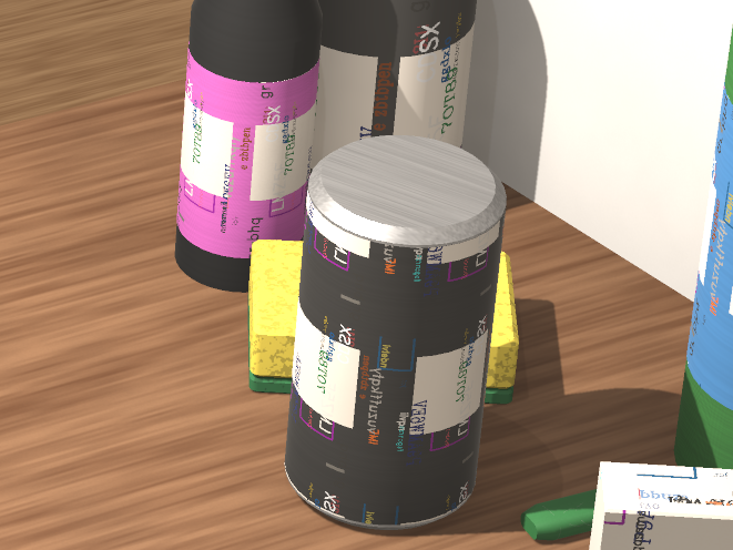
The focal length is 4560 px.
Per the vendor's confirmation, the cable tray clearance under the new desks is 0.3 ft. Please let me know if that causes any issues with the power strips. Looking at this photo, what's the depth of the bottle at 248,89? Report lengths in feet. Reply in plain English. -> The bottle at 248,89 is at a depth of 5.3 ft.
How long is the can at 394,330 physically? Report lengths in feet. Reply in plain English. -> The overall length of the can at 394,330 works out to 0.4 ft.
